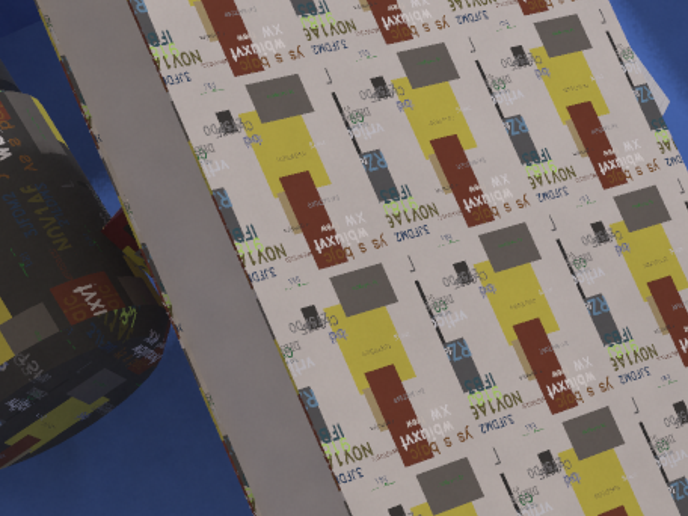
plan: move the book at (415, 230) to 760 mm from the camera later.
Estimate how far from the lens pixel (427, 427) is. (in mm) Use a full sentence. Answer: Pixel (427, 427) has a depth from the camera of 613 mm.
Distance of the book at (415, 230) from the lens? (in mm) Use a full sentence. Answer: The depth at the book at (415, 230) is 635 mm.
